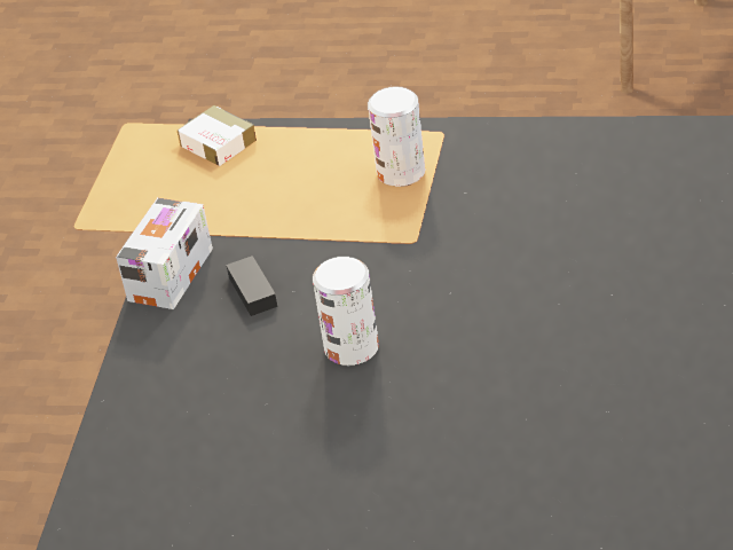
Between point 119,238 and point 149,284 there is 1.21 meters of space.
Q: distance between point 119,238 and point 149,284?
1.21 meters
